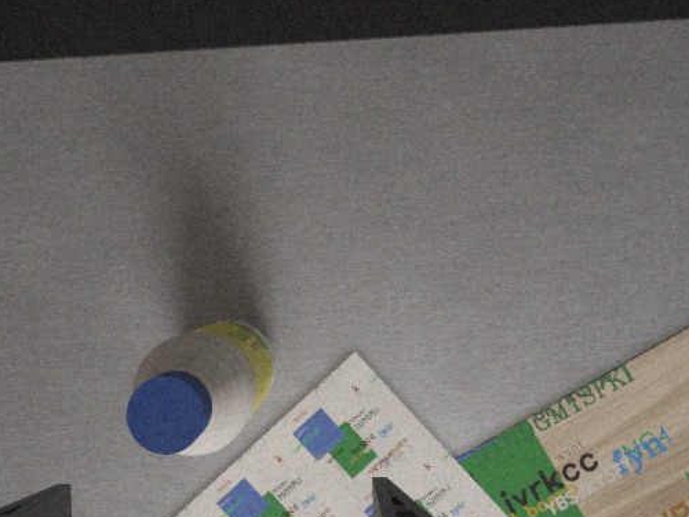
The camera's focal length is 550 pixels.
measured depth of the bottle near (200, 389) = 21.2 cm
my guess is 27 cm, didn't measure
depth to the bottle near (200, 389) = 21.2 cm
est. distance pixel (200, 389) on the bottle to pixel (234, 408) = 2.6 cm
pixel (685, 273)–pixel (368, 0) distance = 100.4 cm
